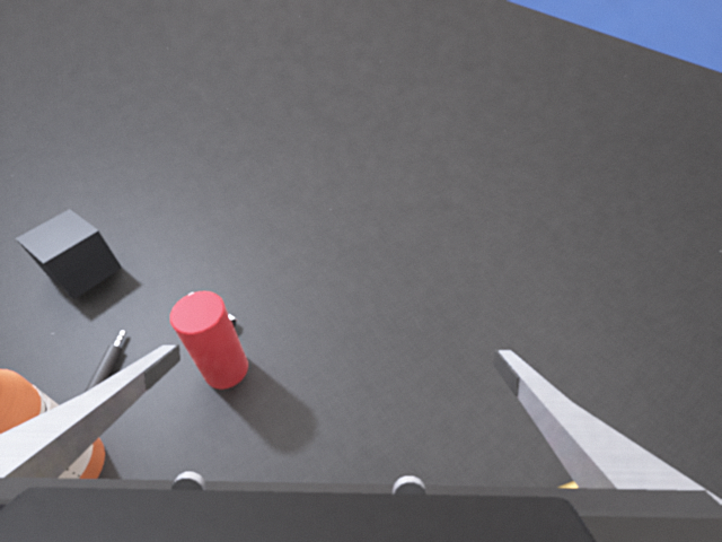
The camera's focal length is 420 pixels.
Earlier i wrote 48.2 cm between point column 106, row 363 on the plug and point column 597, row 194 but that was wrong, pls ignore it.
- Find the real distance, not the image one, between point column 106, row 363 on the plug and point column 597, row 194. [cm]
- About 44.4 cm apart.
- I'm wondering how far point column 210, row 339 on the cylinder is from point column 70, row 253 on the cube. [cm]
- Roughly 15.9 cm in a straight line.
